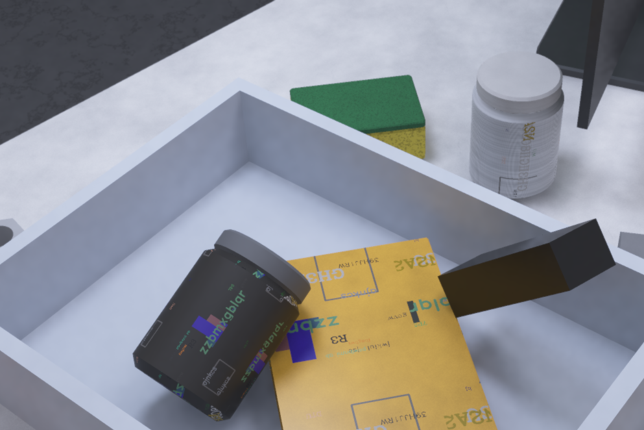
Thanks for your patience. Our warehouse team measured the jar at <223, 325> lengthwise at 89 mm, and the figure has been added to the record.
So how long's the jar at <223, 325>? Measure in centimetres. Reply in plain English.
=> It's 8.9 cm long.
